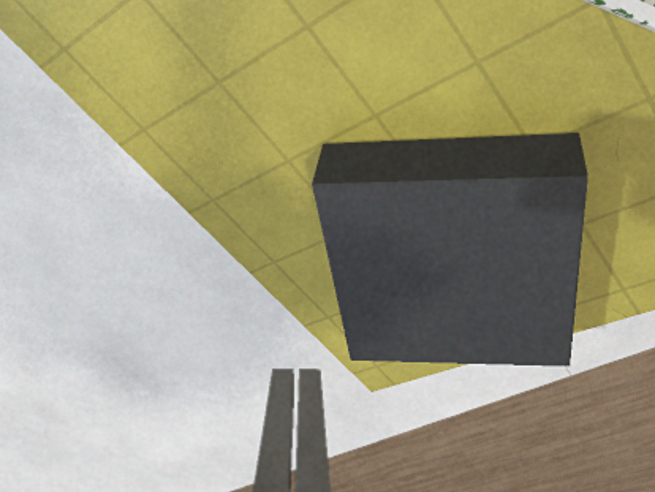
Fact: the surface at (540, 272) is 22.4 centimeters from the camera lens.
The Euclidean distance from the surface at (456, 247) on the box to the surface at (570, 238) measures 3.4 centimeters.
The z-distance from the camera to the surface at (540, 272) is 22.4 centimeters.
